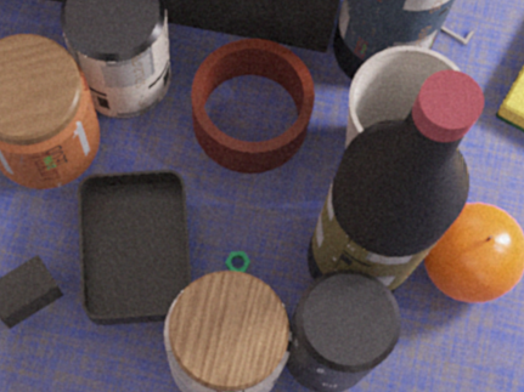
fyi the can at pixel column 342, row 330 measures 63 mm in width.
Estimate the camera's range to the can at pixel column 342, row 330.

~616 mm

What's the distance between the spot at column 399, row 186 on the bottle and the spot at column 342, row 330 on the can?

~122 mm

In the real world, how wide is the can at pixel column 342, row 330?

63 mm

